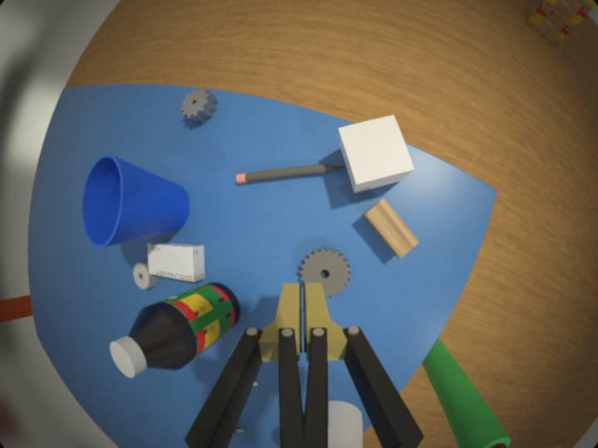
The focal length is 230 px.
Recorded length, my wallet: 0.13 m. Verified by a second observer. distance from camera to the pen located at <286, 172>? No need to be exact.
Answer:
Roughly 0.23 m from the viewpoint.
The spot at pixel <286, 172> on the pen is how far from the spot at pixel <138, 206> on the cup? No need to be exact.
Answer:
Estimated: 0.15 m.
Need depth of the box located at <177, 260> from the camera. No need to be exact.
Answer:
Maybe 0.24 m.
